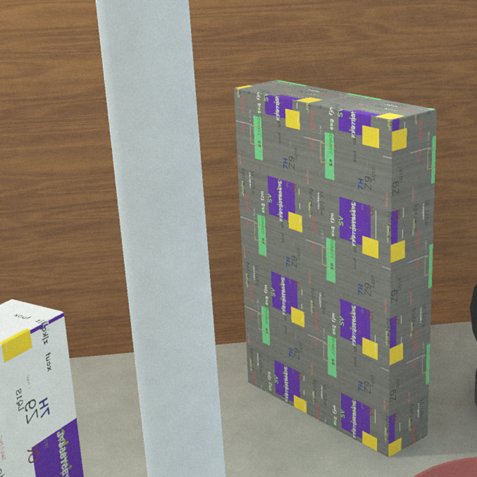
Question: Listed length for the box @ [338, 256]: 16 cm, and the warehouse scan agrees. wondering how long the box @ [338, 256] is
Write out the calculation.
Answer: True span = 16.0 cm (as stated)
There's nothing to calculate: the length is 16.0 cm.
